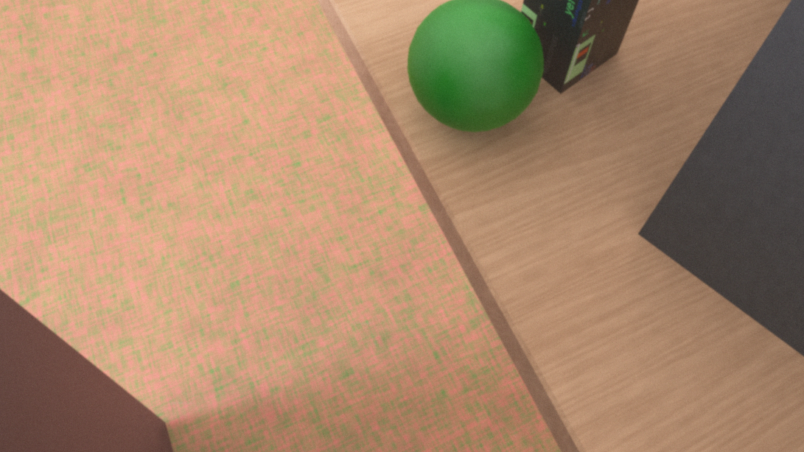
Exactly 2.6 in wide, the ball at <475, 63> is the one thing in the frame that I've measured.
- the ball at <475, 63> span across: 2.6 in
